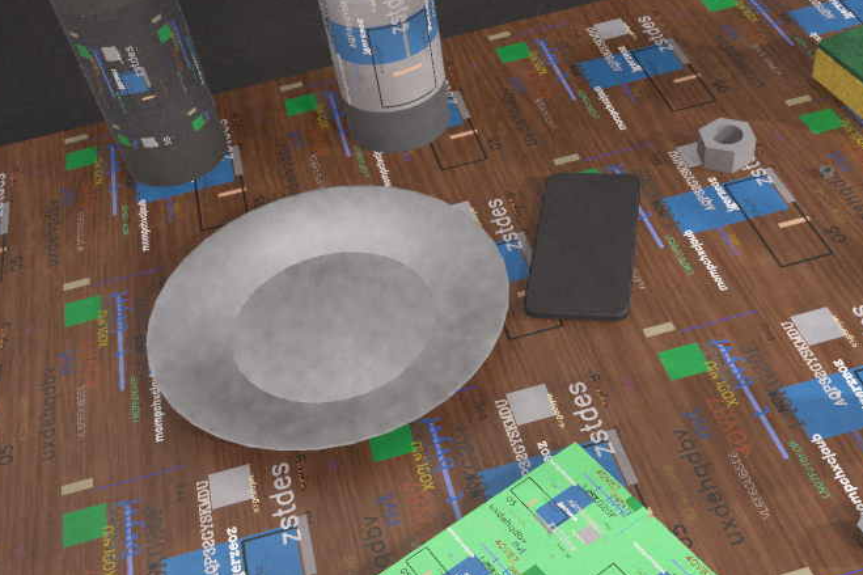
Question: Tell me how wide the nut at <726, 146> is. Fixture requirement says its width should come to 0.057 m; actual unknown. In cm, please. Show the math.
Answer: Distance: about 74.4 cm
Endpoints: (698, 143), (753, 148)
Size in the image = sqrt((753 - 698)^2 + (148 - 143)^2) = 55 px
Focal length: about 980 px
Real size = distance * size in the image / focal length = 74.4 * 55 / 980 = 4.2 cm
